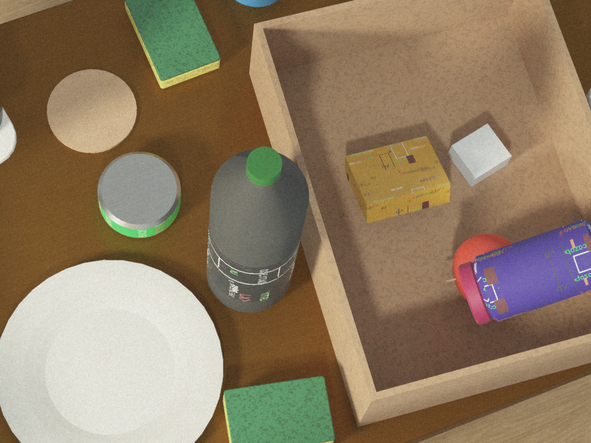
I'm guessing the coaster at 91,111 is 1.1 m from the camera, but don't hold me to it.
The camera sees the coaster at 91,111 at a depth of 1.65 m.
